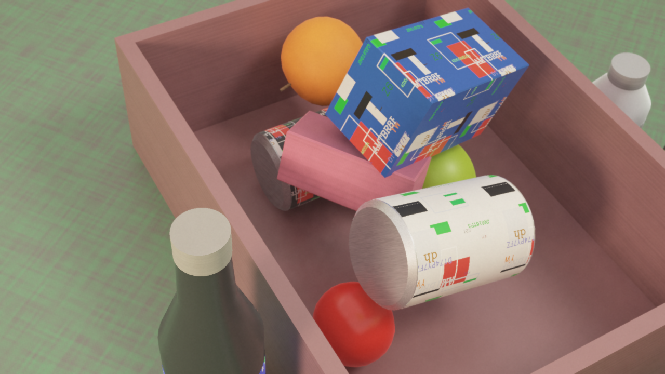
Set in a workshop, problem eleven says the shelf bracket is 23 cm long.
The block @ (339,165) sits 66.7 cm from the camera.
